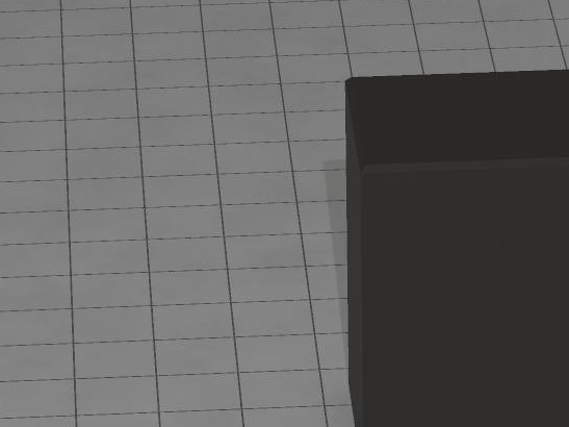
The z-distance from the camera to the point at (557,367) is 11 ft.
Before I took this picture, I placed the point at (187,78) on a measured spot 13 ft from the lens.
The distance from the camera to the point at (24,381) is 11 ft.
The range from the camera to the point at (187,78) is 13 ft.
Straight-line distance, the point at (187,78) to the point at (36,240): 1 ft.
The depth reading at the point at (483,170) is 11 ft.
